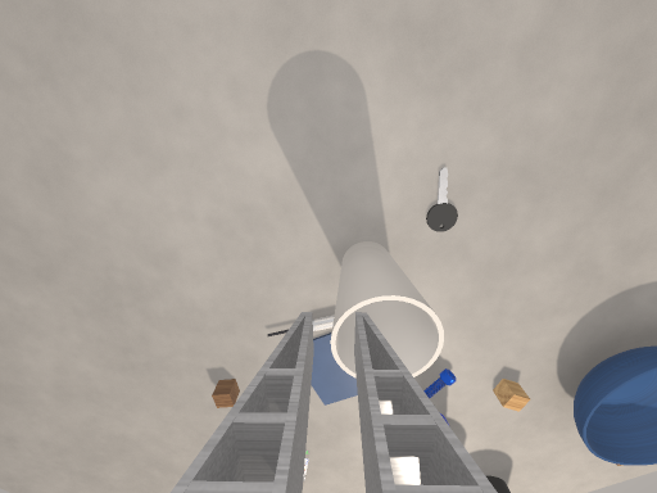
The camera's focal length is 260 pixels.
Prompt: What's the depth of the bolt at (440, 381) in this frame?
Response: approximately 29.6 cm

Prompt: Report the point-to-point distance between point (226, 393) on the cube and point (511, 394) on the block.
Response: approximately 31.4 cm

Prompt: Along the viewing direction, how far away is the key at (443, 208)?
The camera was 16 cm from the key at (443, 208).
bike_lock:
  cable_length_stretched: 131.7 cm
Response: 16 cm

